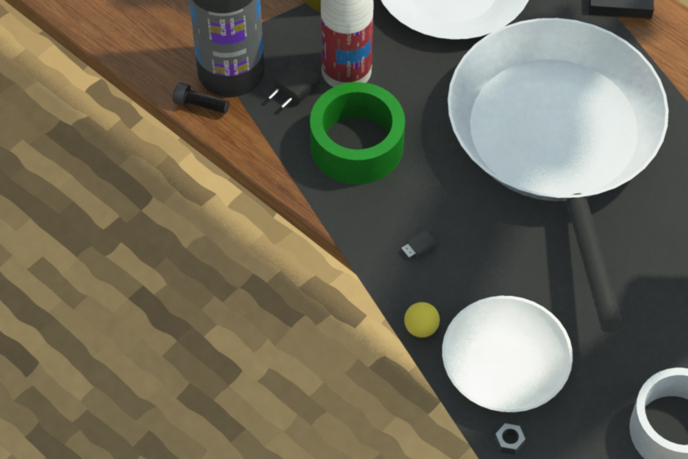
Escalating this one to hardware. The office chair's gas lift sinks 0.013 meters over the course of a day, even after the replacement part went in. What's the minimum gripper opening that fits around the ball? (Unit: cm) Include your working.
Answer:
Distance from the camera ≈ 173.4 cm
Opposite edges: (404, 316), (438, 322)
Size in pixels = √((438 − 404)² + (322 − 316)²) = 35 px
Focal length ≈ 1700 px
Actual size = distance from the camera × size in pixels / focal length = 173.4 × 35 / 1700 = 3.6 cm
